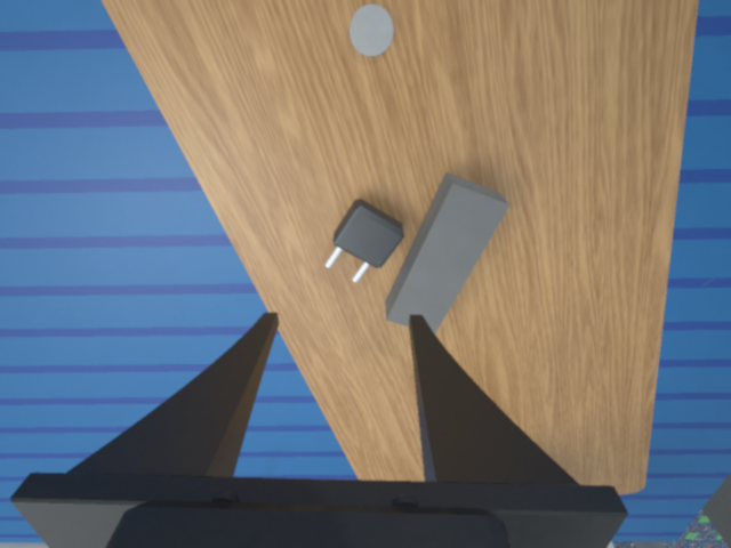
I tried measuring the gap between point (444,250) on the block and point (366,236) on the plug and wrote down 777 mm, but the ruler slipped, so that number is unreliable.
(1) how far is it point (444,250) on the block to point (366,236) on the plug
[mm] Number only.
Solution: 44
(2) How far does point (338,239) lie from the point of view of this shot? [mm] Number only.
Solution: 214
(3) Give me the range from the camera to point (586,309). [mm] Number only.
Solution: 258
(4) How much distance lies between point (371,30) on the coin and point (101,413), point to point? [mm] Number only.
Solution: 342
